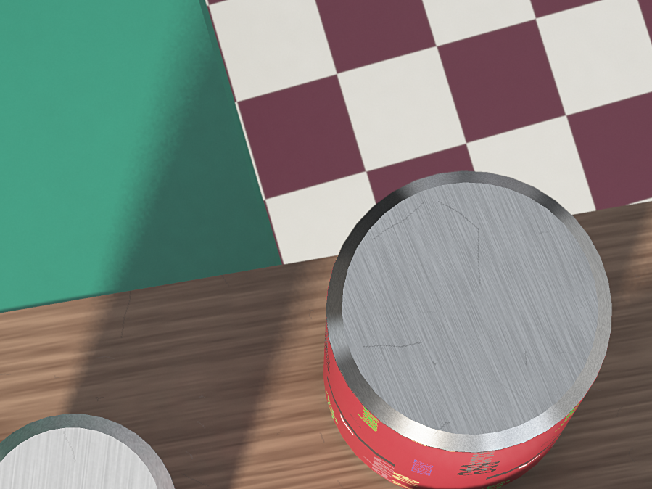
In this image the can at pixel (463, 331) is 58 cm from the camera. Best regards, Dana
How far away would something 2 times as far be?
It works out to 116 cm.
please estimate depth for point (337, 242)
127.7 cm from the camera.
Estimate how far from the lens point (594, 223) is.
That's 67 cm.
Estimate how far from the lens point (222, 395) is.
The camera is 66.2 cm from point (222, 395).
